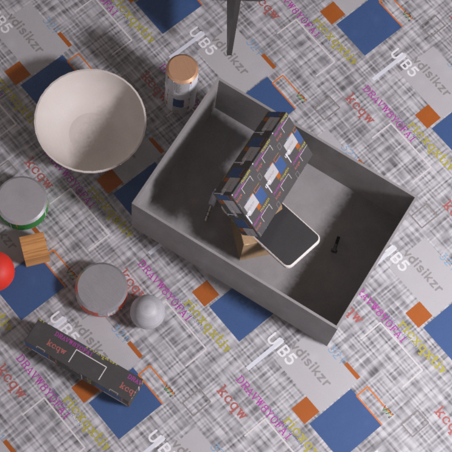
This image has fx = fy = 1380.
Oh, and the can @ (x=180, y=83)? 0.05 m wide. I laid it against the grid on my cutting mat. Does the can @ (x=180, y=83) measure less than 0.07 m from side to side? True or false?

True

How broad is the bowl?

0.18 m

